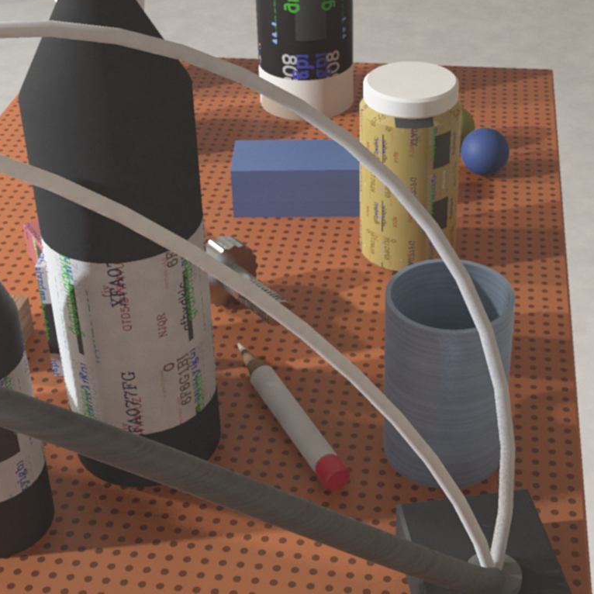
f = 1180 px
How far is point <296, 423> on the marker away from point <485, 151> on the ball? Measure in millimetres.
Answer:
345 millimeters.
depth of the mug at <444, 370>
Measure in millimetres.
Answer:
630 millimeters.
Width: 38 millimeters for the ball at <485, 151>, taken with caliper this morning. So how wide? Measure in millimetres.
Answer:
38 millimeters.
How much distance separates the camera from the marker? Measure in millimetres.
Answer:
696 millimeters.
